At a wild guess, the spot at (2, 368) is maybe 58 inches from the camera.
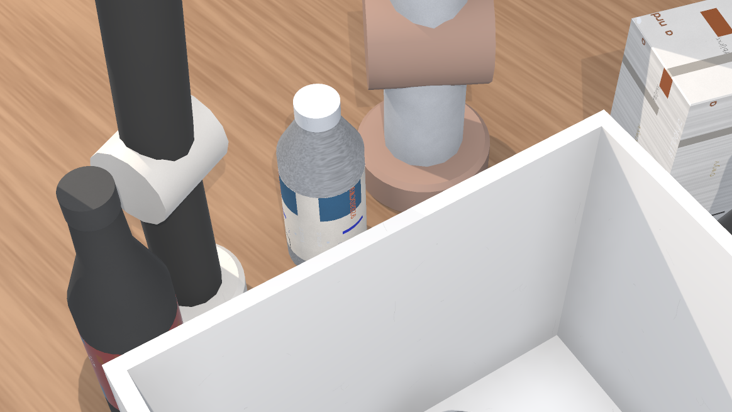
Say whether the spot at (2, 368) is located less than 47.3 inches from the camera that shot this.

Yes.

